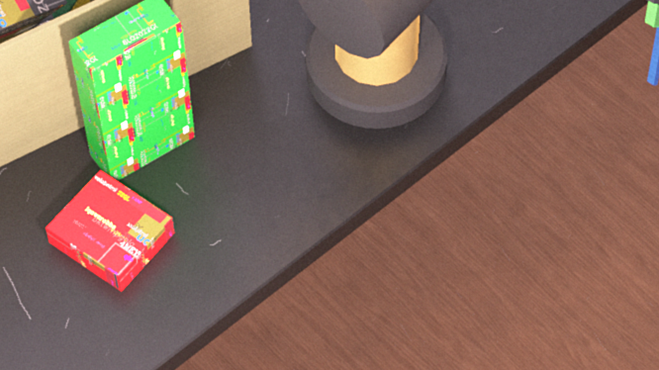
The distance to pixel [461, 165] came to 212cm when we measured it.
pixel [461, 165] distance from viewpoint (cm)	212
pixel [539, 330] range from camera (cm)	202
